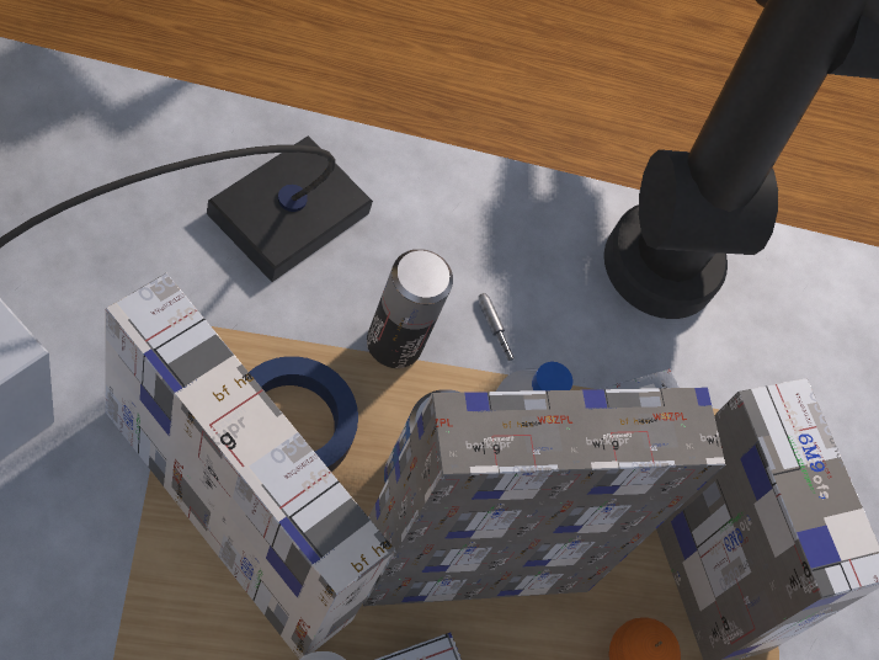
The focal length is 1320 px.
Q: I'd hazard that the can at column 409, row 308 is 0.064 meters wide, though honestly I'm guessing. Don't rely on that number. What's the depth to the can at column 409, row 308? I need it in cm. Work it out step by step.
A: Physical span ≈ 5.2 cm
Endpoints: (380, 296), (436, 320)
Span in the image = √((436 − 380)² + (320 − 296)²) = 61 px
Distance from the camera = focal length × physical span ÷ span in the image = 1320 × 5.2 ÷ 61 = 112.5 cm
